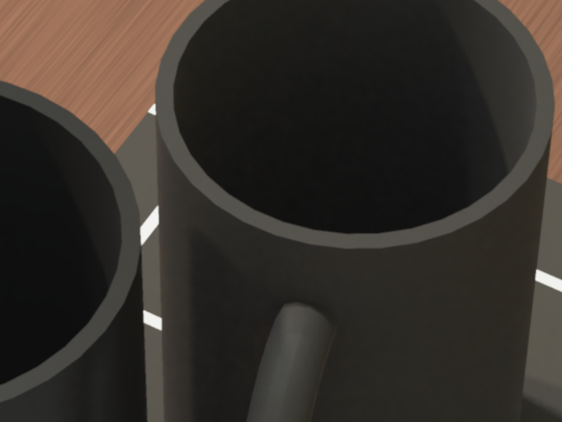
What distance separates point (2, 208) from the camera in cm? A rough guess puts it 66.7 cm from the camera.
54.8 cm.
